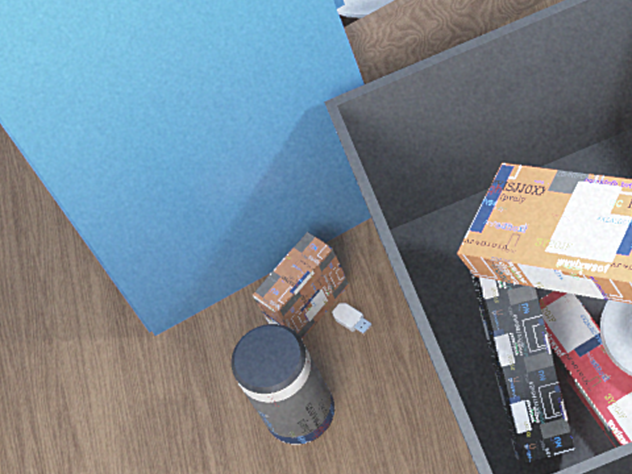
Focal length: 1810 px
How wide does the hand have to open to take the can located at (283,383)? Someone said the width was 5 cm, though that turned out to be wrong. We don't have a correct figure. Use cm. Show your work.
Depth ~ 154.7 cm
Edges: (250, 402), (316, 366)
Apparent span = sqrt((316 - 250)**2 + (402 - 366)**2) = 75 px
Physical span = depth * apparent span / focal length = 154.7 * 75 / 1810 = 6.4 cm
